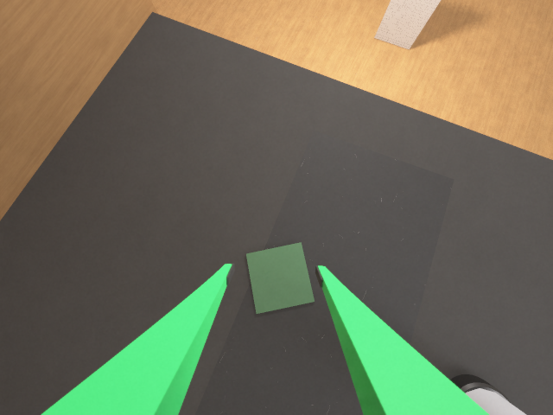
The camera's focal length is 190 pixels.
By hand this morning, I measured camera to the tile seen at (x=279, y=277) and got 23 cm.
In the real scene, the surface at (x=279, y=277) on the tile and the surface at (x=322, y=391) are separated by 13 cm, point to point.
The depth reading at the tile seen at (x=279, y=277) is 23 cm.
